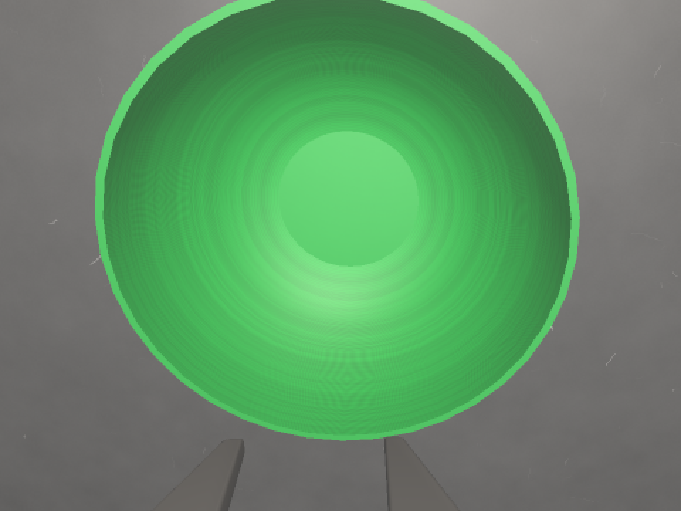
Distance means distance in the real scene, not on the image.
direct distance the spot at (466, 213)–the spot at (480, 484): 0.2 meters
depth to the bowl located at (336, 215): 0.25 meters
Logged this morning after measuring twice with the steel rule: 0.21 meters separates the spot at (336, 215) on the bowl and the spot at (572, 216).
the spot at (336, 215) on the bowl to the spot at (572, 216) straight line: 0.21 meters
